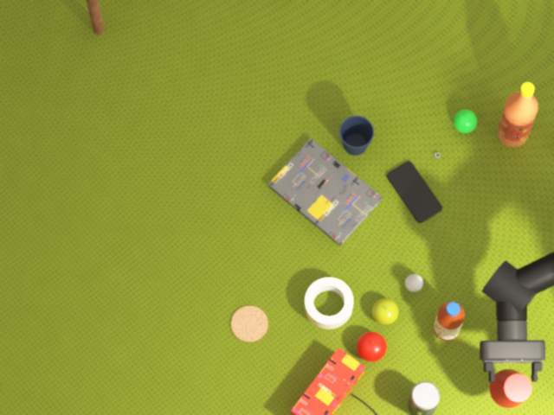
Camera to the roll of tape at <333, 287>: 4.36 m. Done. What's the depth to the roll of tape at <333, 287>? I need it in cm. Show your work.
Distance from the camera ≈ 436.0 cm, as given
Answer: 436.0 cm
